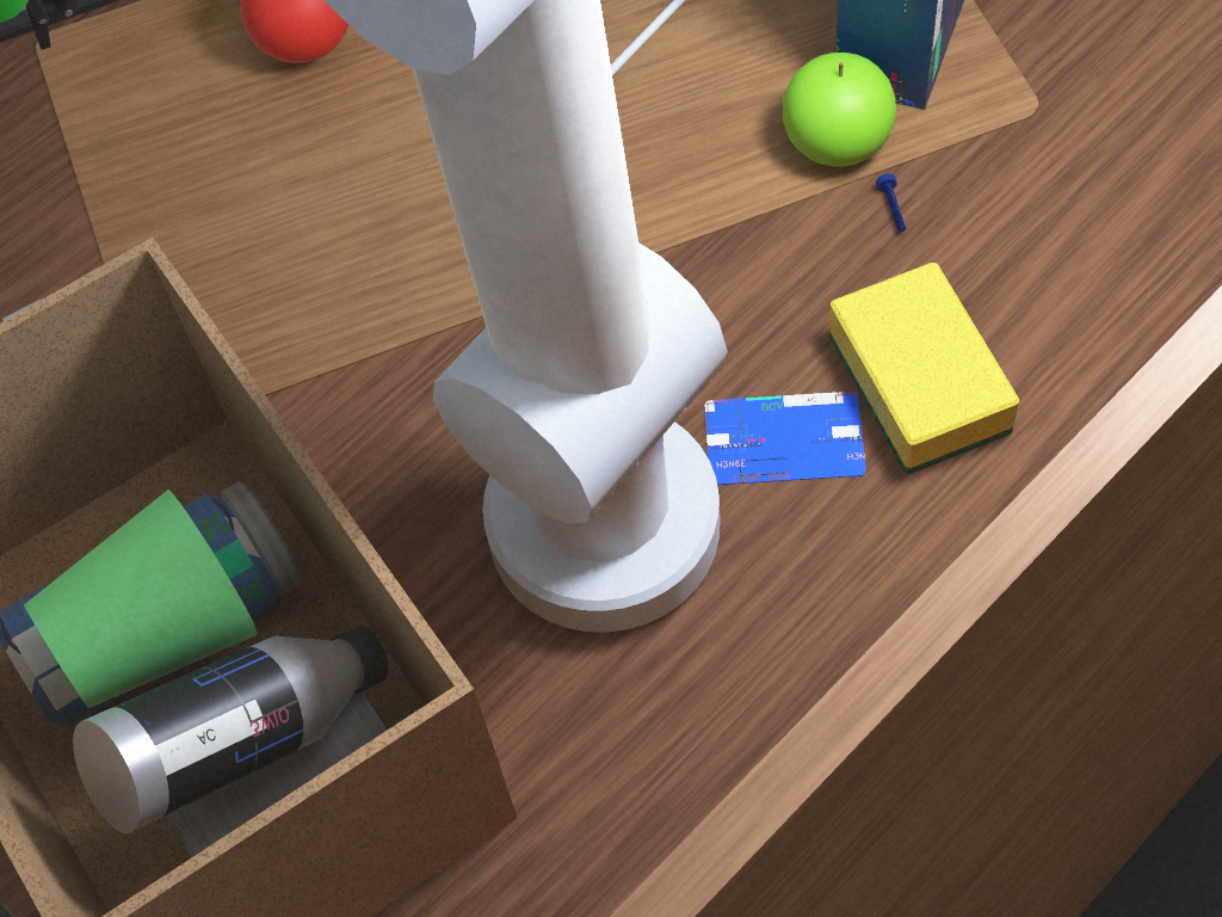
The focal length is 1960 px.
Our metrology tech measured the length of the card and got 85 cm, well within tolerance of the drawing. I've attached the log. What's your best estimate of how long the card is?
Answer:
About 85mm, going by the photo. Is 85 cm a typo?
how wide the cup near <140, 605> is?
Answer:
My estimate is 85mm.
